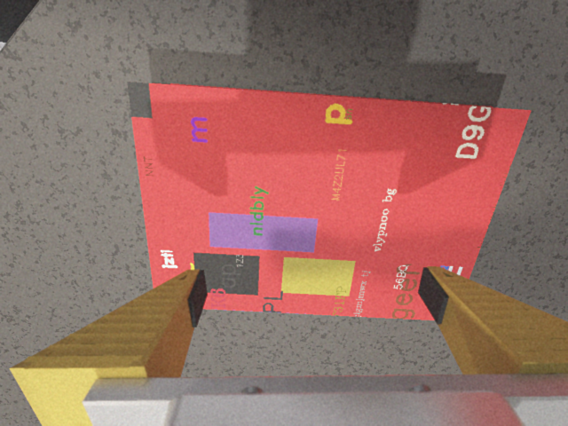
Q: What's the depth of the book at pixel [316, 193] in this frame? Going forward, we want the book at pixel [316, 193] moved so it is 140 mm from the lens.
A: 144 mm
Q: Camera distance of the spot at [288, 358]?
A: 223 mm
